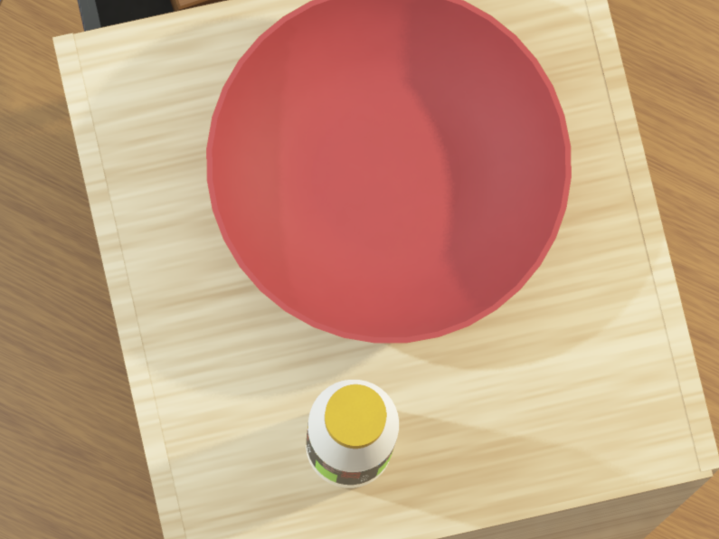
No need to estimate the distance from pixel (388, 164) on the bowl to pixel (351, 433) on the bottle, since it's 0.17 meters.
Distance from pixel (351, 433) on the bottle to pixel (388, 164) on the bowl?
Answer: 0.17 meters.
